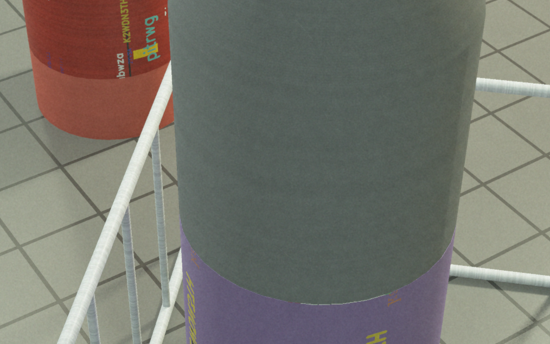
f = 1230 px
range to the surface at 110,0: 609 mm
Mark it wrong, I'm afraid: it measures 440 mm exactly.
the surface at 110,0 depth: 440 mm
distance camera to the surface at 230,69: 227 mm
